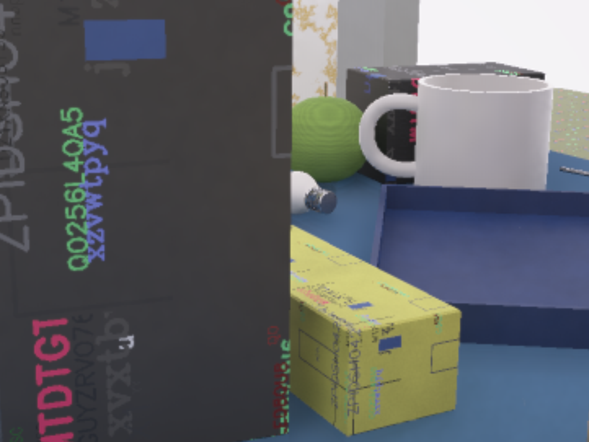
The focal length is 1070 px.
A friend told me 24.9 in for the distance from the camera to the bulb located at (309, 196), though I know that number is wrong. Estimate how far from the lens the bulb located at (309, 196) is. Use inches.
24.7
